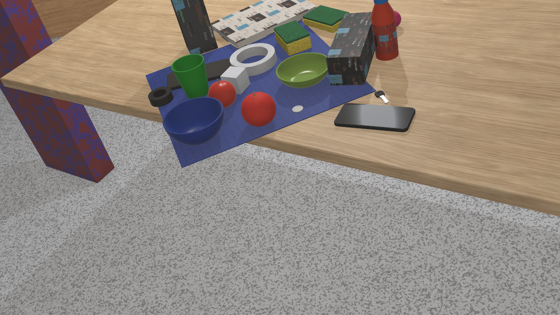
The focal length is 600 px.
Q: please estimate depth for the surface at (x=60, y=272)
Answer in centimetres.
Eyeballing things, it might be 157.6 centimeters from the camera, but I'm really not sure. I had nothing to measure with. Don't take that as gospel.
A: roughly 219.8 centimeters
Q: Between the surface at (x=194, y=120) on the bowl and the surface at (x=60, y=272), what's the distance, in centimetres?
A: roughly 124.4 centimeters
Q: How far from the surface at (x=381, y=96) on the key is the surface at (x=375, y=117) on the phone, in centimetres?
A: roughly 8 centimeters
